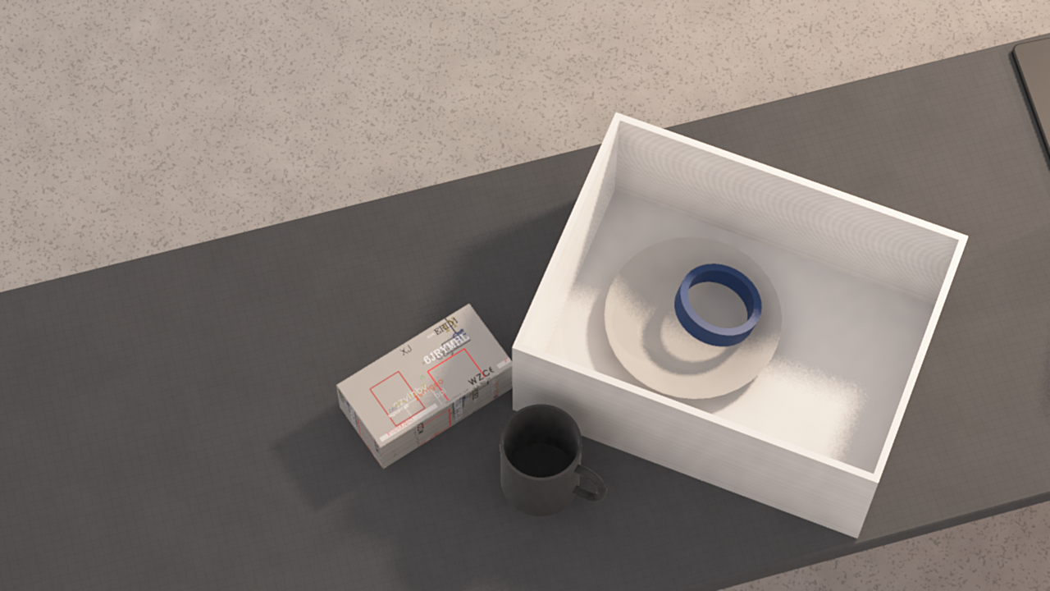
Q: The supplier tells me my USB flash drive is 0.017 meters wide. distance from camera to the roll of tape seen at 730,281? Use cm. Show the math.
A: Real size ≈ 9.2 cm
Opposite edges: (680, 286), (755, 324)
Size in the image = sqrt((755 - 680)^2 + (324 - 286)^2) = 84 px
Focal length ≈ 2490 px
Distance from the camera = focal length * real size / size in the image = 2490 * 9.2 / 84 = 272.7 cm
